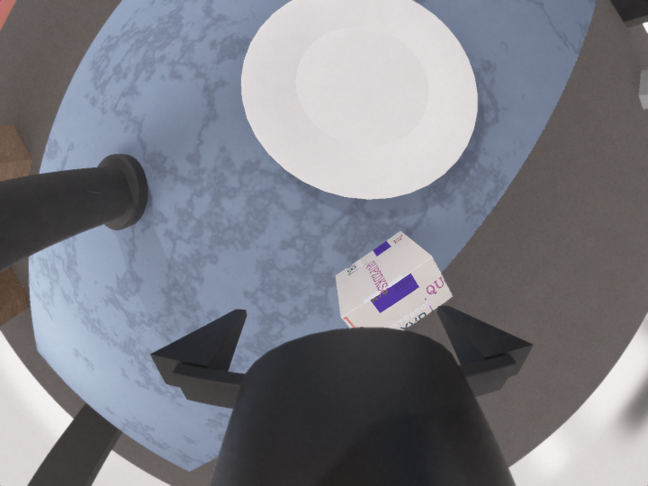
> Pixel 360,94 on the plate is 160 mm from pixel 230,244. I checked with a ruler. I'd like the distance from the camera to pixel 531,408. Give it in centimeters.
110.1 centimeters
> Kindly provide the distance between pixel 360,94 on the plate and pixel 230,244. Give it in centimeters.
16 centimeters
